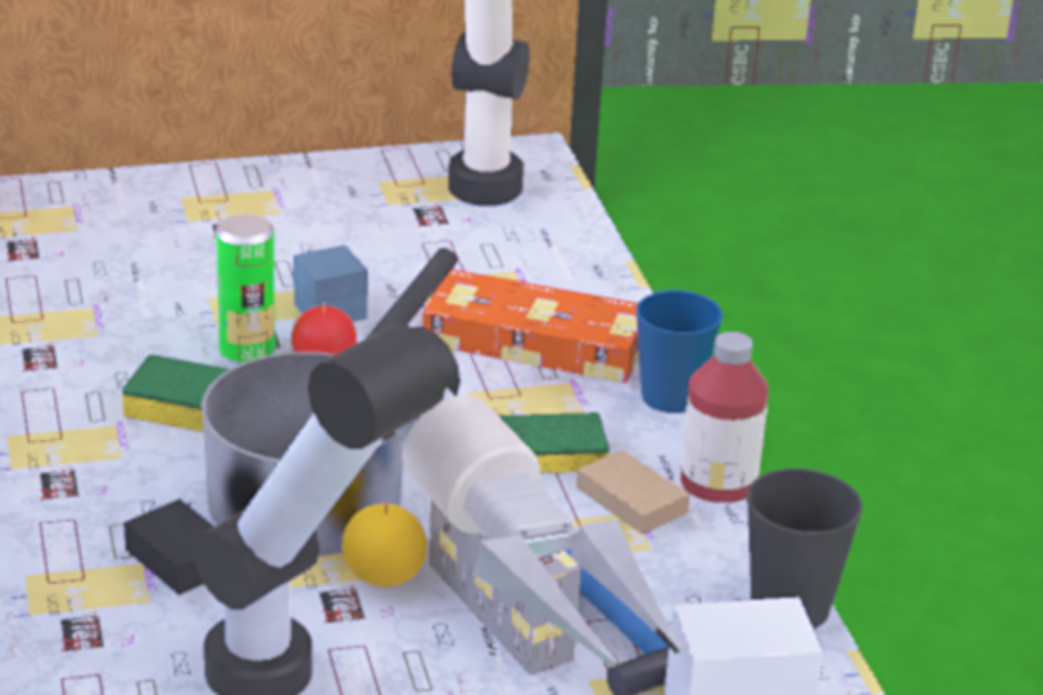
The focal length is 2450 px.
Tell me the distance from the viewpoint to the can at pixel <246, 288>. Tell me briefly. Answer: Approximately 2.2 metres.
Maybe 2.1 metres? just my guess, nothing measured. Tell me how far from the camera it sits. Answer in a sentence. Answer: The camera is 2.2 metres from the can at pixel <246, 288>.
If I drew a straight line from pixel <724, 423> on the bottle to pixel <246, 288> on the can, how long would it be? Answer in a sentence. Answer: The distance is about 0.5 metres.
